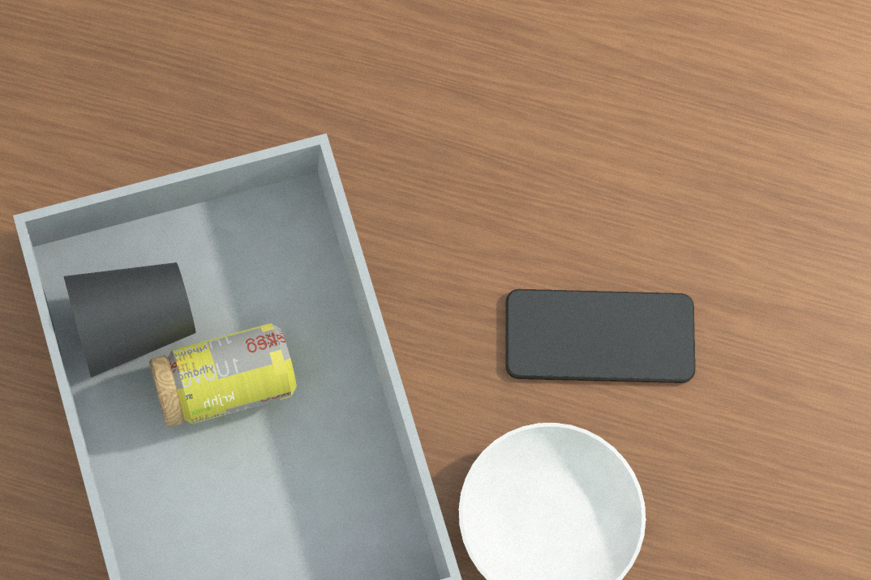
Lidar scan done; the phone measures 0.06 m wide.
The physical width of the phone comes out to 0.06 m.
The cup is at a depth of 1.48 m.
